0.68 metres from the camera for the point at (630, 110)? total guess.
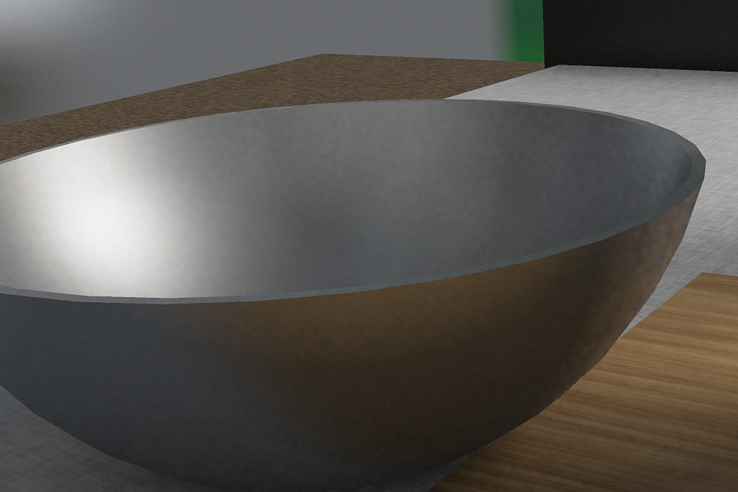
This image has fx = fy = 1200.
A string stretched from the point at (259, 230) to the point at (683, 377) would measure 0.13 metres.
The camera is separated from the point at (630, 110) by 0.65 metres.
